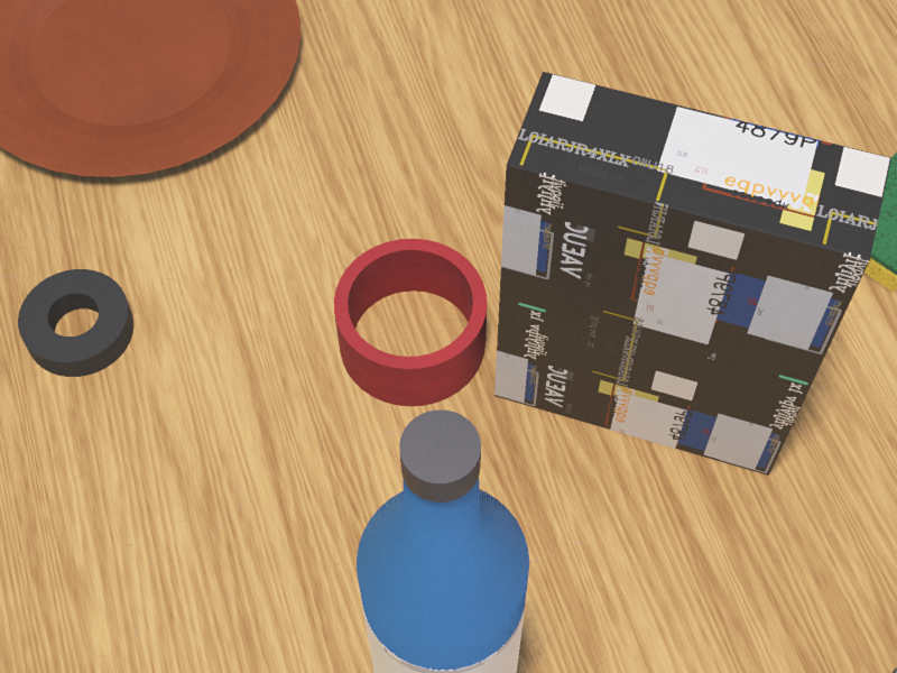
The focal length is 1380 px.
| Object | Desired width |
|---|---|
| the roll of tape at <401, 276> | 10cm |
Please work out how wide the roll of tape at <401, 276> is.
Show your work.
Depth ≈ 82.6 cm
Opposite edges: (335, 323), (486, 323)
Span in the image = 486 − 335 = 151 px
Physical span = depth × span in the image ÷ focal length = 82.6 × 151 ÷ 1380 = 9.0 cm
